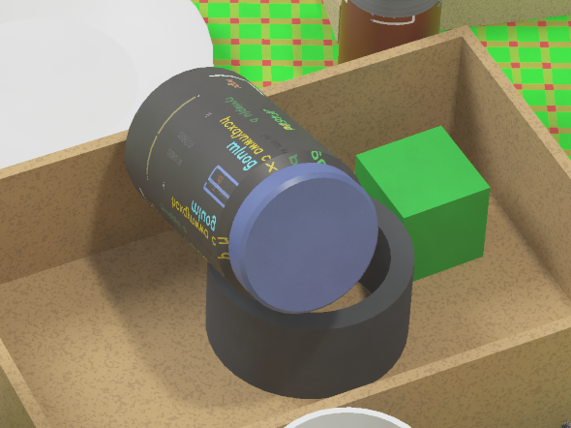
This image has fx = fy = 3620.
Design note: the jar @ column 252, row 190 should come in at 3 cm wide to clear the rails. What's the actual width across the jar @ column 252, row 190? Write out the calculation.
Depth ≈ 164.6 cm
Edges: (198, 251), (304, 129)
Size in pixels = √((304 − 198)² + (251 − 129)²) = 162 px
Actual size = depth × size in pixels / focal length = 164.6 × 162 / 3620 = 7.4 cm
